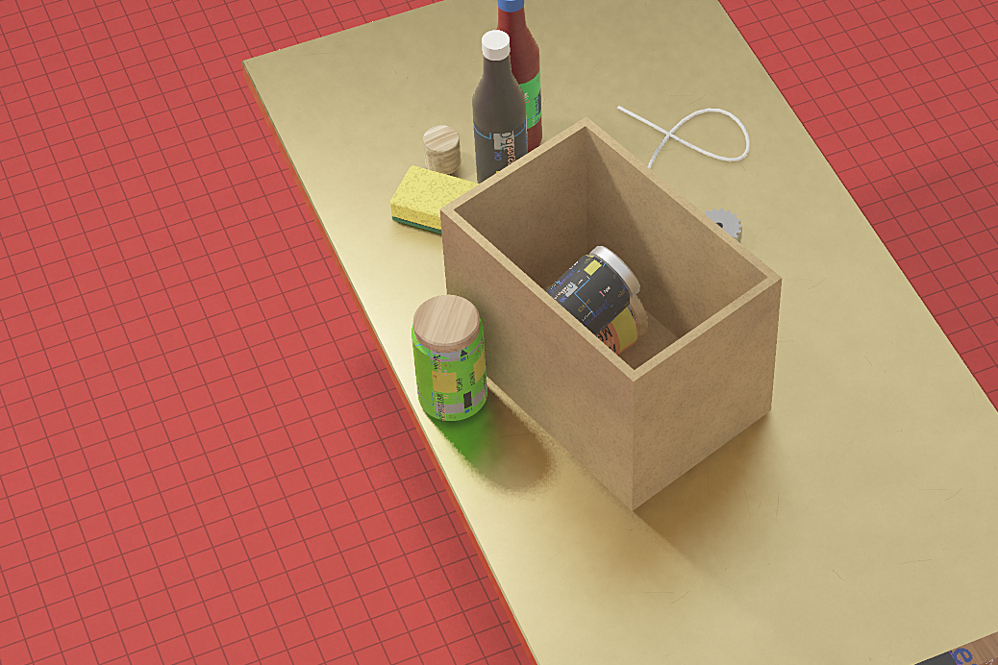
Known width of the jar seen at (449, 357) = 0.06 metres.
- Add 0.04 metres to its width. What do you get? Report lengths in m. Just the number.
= 0.1
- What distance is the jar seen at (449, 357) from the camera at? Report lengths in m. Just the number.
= 2.07
